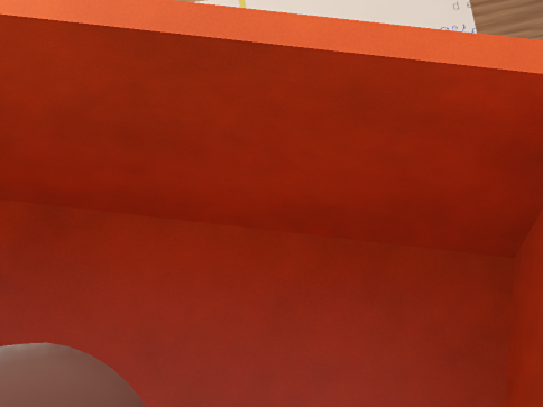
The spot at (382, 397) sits 75 centimetres from the camera.
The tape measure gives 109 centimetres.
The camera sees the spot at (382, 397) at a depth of 109 centimetres.
